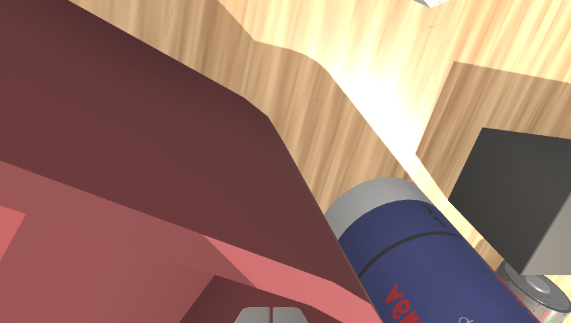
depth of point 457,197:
0.187 m
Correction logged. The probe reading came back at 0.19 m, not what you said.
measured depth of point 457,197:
0.19 m
